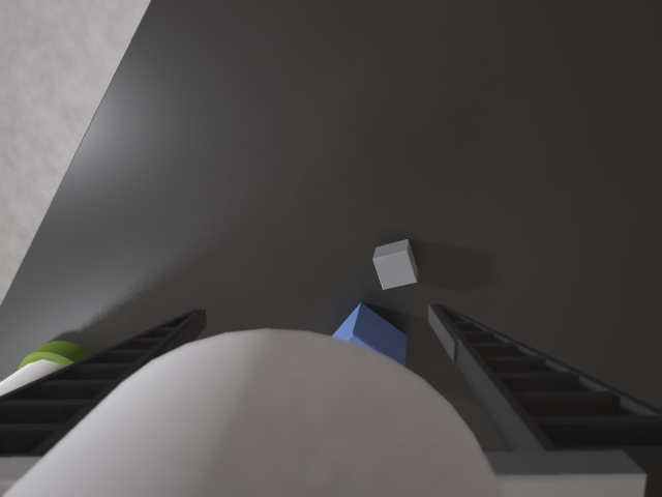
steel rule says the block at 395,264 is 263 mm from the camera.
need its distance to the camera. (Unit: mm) 263
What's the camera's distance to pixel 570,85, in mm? 228
